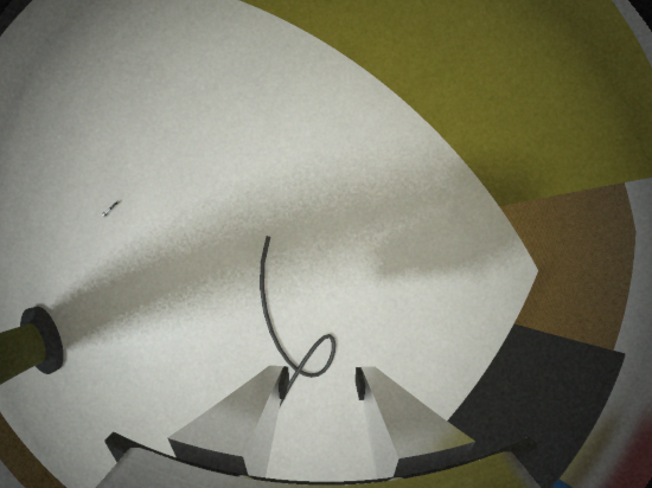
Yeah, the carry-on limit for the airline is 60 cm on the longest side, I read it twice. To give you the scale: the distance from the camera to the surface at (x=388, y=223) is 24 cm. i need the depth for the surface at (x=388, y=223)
24 cm
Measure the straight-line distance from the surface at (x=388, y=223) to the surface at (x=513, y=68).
34 cm
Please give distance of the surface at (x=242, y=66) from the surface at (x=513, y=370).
75 cm
